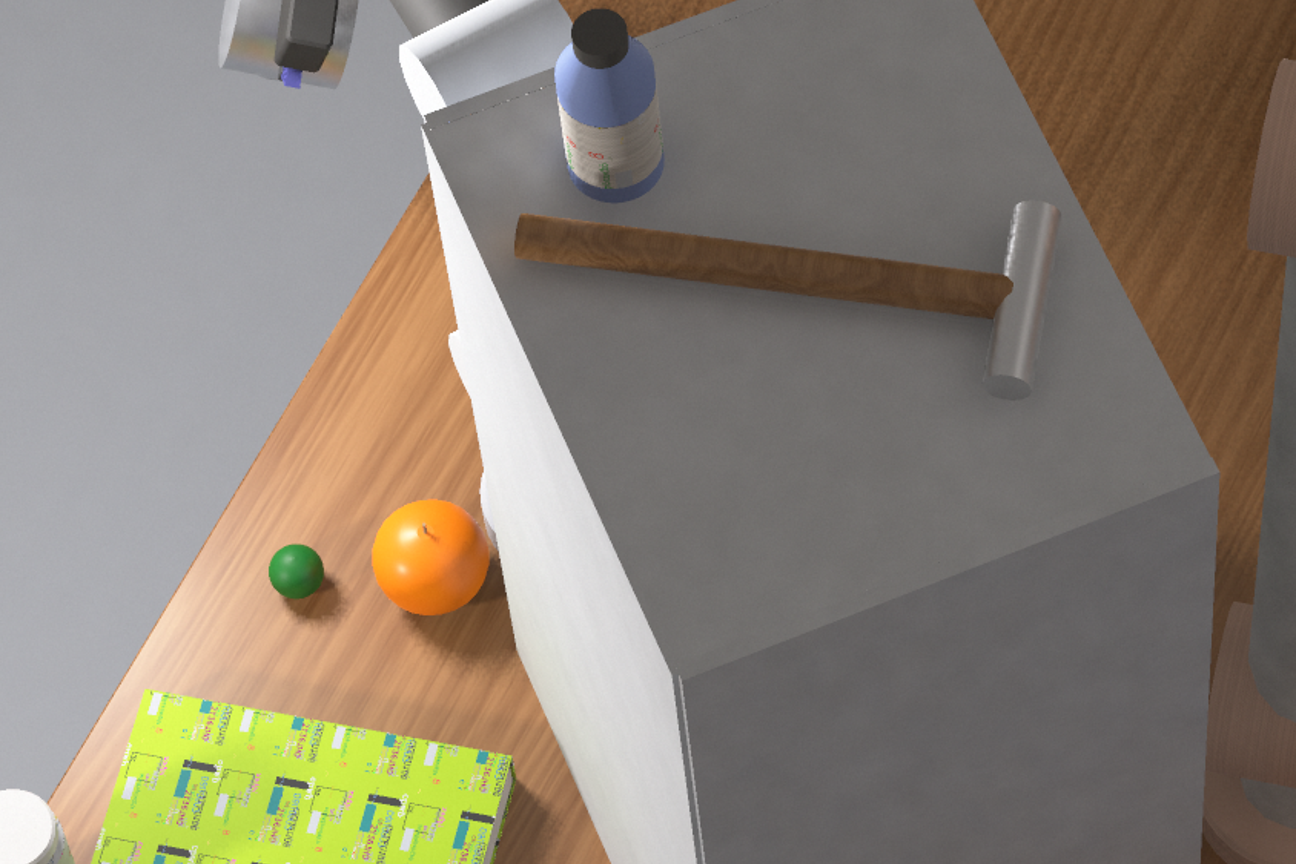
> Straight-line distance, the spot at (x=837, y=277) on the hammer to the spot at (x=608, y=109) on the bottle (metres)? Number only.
0.15
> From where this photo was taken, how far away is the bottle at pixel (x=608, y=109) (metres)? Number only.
3.05
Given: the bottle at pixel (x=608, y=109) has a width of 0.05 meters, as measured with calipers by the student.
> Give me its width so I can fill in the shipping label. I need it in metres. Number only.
0.05
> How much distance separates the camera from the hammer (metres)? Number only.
2.93
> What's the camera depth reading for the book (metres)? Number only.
3.43
